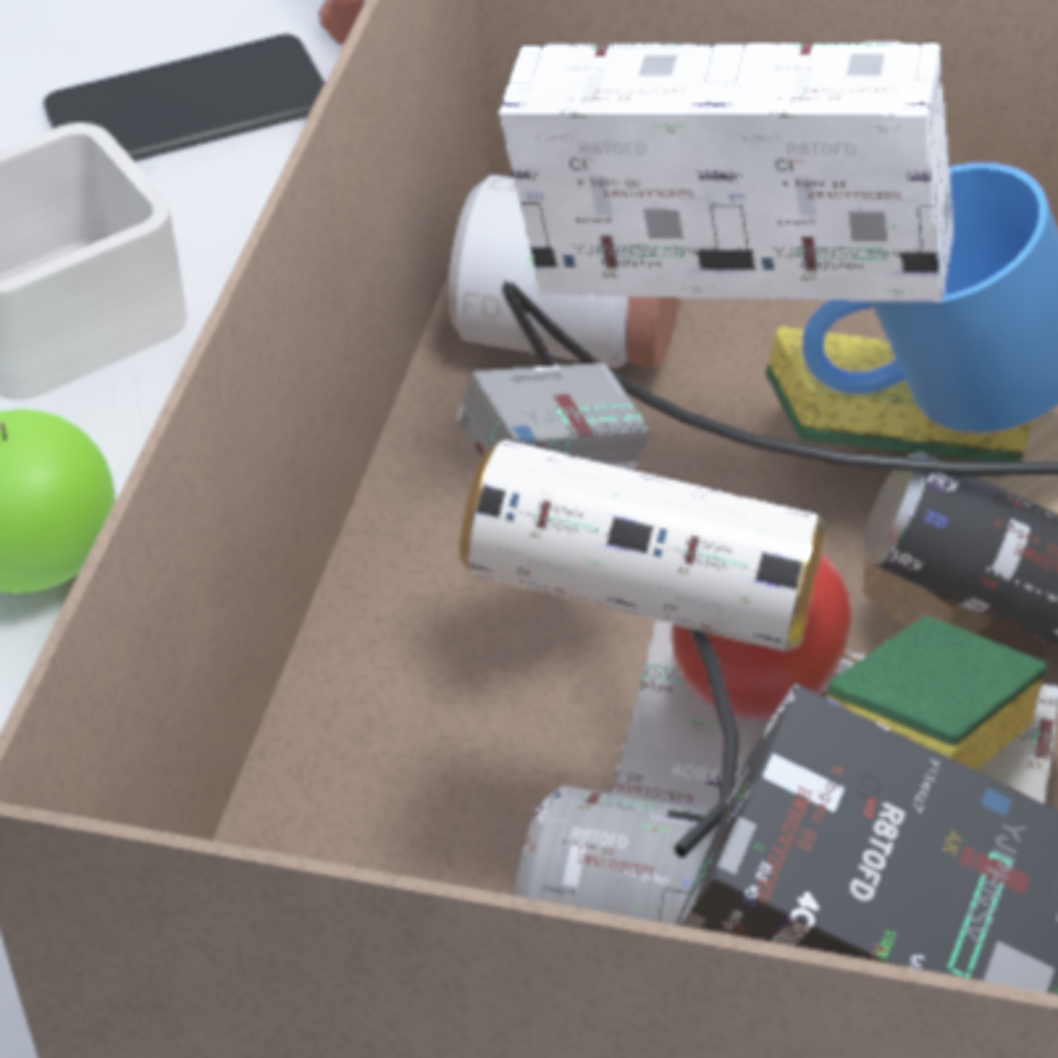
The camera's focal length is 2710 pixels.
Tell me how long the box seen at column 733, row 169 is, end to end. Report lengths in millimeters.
179 mm
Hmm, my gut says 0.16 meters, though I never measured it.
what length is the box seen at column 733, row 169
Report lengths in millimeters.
179 mm
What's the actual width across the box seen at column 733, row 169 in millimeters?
108 mm
